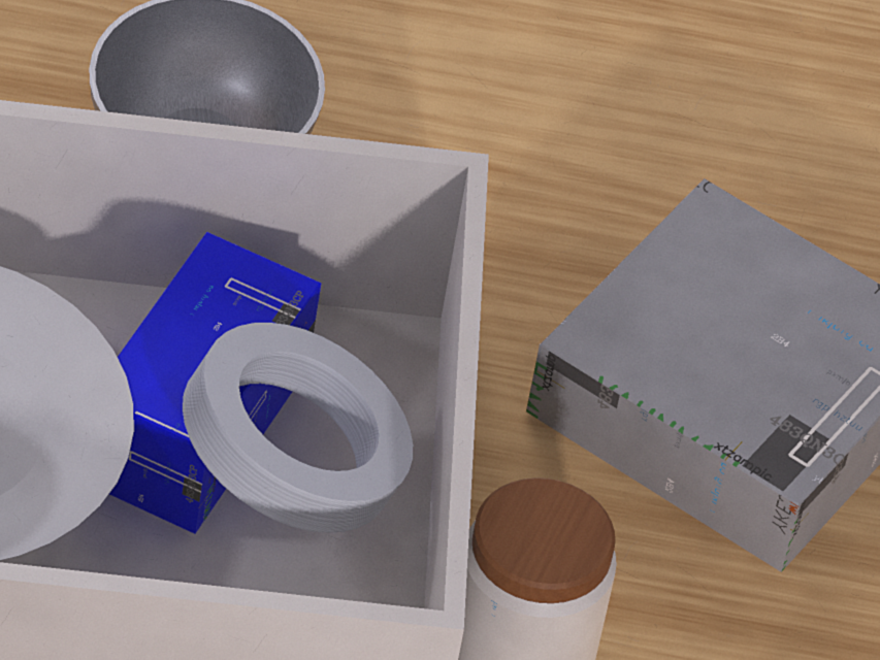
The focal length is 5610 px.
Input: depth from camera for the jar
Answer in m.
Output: About 2.66 m.
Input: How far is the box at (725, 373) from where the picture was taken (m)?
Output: About 2.81 m.
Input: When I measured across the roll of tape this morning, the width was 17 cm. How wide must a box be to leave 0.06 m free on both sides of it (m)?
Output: 0.29 m.
